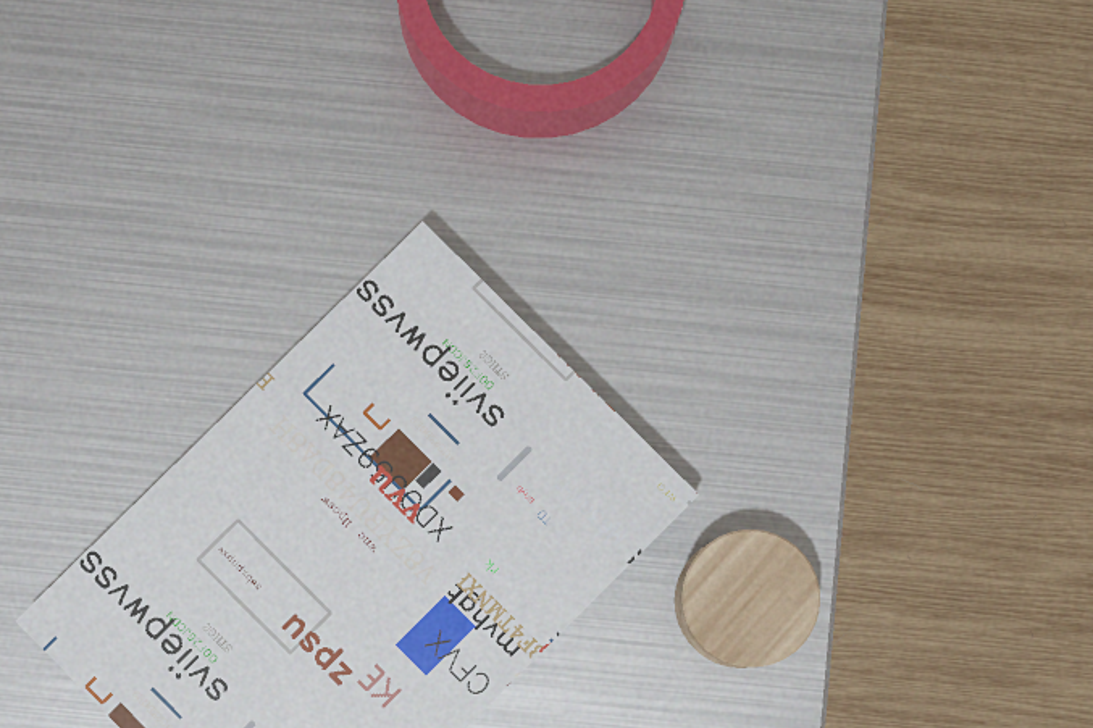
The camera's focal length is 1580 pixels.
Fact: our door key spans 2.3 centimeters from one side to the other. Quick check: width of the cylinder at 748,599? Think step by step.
Distance: about 49.5 cm
Opposite edges: (675, 598), (819, 598)
Size in pixels = 819 - 675 = 144 px
True size = distance * size in pixels / focal length = 49.5 * 144 / 1580 = 4.5 cm
